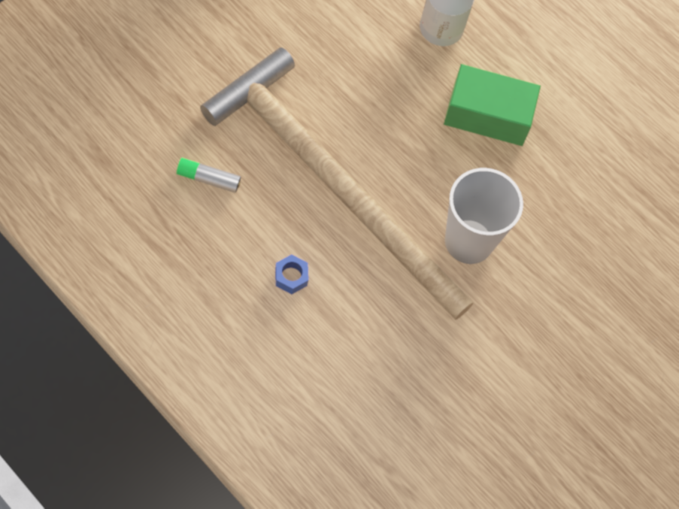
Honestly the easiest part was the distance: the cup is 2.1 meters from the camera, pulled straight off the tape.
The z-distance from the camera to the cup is 2.1 meters.
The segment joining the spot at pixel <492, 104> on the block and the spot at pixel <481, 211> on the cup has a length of 0.15 meters.
